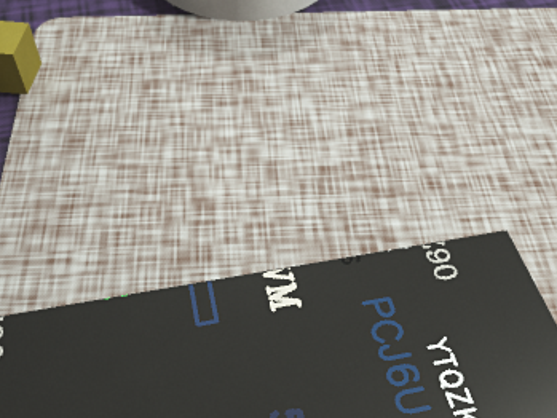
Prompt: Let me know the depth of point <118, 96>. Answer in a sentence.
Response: The camera is separated from point <118, 96> by 28.1 cm.

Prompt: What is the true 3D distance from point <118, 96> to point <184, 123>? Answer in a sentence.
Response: Measured in 3D, the distance from point <118, 96> to point <184, 123> is 3.3 cm.

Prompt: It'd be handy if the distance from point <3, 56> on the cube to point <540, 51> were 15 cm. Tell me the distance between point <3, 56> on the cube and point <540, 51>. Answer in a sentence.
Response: The direct distance between point <3, 56> on the cube and point <540, 51> works out to 23.5 cm.

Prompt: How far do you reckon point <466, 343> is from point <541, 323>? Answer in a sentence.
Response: The straight-line distance between point <466, 343> and point <541, 323> is 2.6 cm.

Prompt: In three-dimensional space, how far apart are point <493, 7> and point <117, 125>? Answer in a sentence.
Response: Going straight from point <493, 7> to point <117, 125> covers 19.4 cm.

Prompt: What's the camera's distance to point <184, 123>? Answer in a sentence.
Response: The distance from the camera to point <184, 123> is 27.2 cm.

